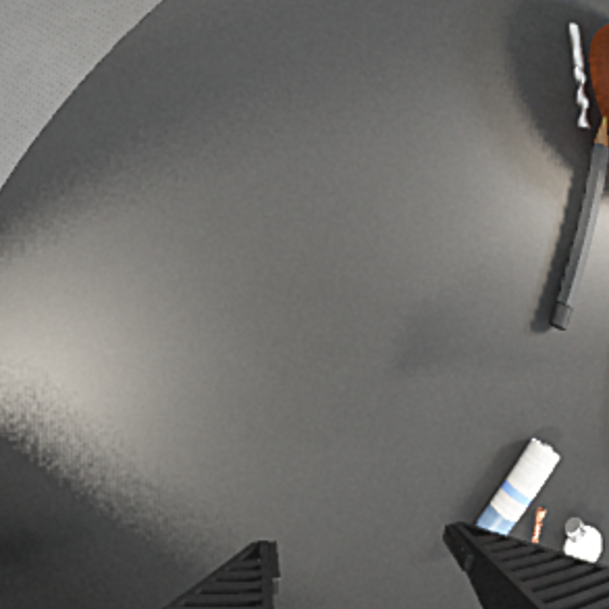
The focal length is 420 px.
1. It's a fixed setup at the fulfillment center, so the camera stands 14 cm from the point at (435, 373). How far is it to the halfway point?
7 cm
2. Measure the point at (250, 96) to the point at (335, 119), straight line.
around 2.7 cm
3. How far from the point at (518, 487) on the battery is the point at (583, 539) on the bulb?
around 5.9 cm
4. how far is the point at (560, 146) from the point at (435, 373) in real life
around 10.2 cm
